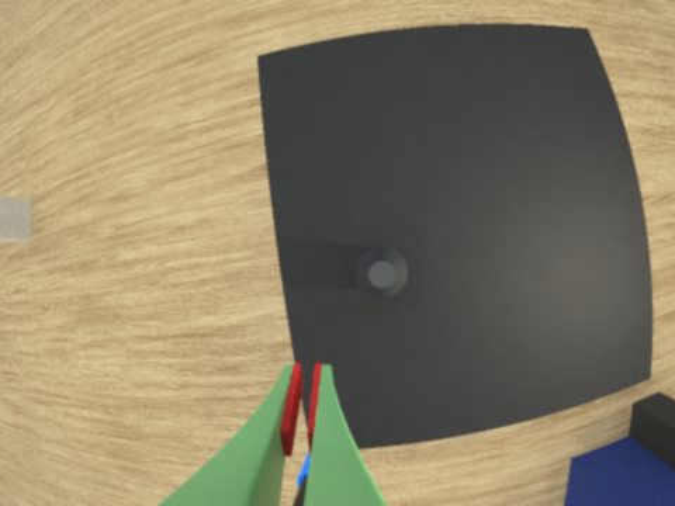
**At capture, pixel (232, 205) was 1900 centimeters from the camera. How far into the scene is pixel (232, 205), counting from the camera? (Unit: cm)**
About 143.5 centimeters, going by the photo. Is 1900 centimeters a typo?

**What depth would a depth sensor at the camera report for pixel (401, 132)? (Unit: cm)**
57.2 centimeters

